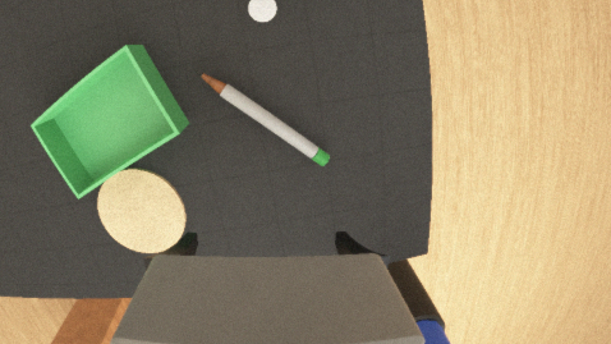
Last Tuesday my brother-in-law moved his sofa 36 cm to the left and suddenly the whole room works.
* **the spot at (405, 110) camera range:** 27 cm.
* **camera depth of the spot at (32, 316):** 140 cm.
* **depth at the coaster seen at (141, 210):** 27 cm.
